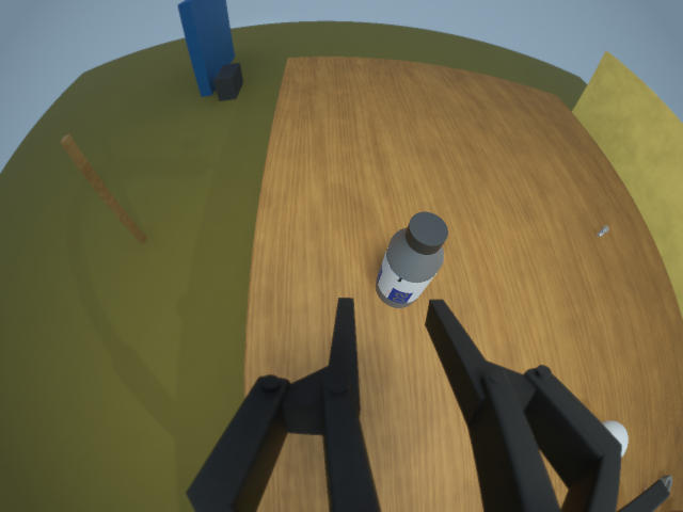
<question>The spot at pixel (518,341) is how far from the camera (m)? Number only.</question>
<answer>0.27</answer>
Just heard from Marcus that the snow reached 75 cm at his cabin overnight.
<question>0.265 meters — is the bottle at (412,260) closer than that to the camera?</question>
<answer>yes</answer>
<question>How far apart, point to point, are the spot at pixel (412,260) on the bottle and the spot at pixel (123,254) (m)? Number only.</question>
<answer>1.631</answer>
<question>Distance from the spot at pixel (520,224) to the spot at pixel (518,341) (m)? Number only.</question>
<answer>0.168</answer>
